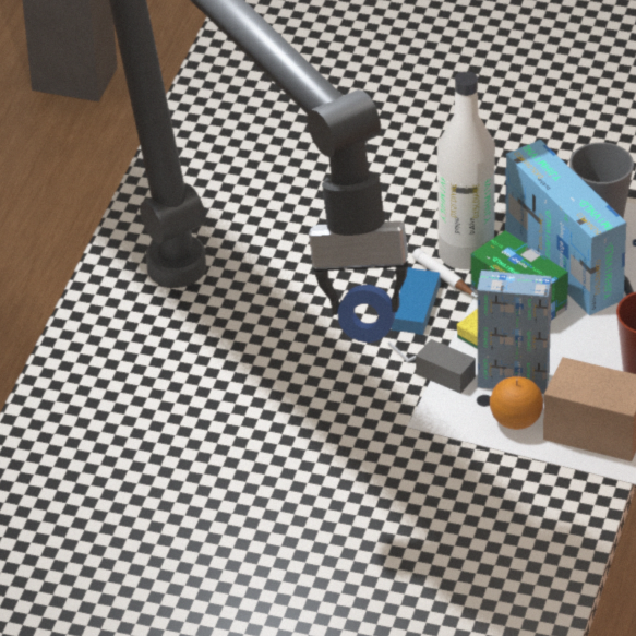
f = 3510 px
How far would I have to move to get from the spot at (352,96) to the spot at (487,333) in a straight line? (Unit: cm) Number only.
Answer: 46
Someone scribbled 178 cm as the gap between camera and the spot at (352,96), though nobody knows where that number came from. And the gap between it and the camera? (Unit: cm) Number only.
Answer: 417
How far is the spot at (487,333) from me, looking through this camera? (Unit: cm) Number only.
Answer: 449
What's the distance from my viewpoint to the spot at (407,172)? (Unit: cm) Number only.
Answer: 489
